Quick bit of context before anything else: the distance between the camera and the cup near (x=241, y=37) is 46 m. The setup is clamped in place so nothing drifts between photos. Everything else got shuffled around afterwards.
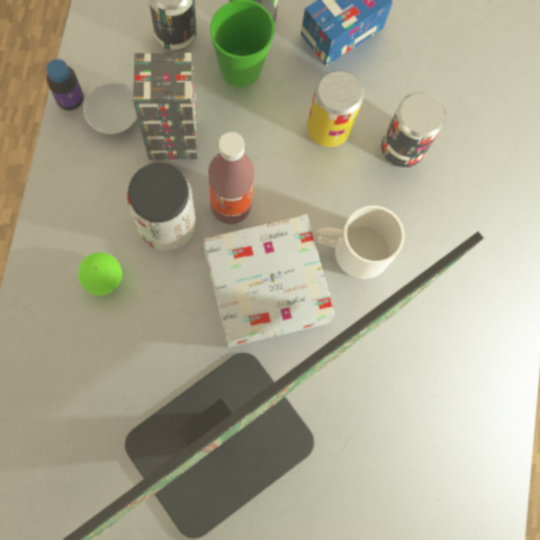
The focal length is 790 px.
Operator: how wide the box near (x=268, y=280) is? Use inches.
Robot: about 5.8 inches
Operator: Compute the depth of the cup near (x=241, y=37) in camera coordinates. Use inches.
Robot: It looks closer to 46.3 inches, so I'd double-check that 46 m.
